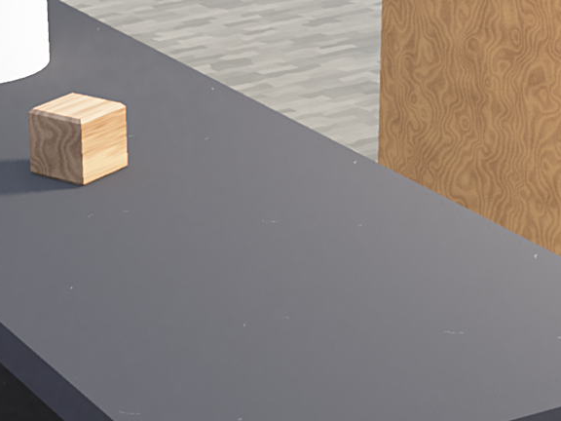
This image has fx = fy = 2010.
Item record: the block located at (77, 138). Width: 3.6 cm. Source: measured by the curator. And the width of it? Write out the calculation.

Real size ≈ 3.6 cm (given)
Answer: 3.6 cm
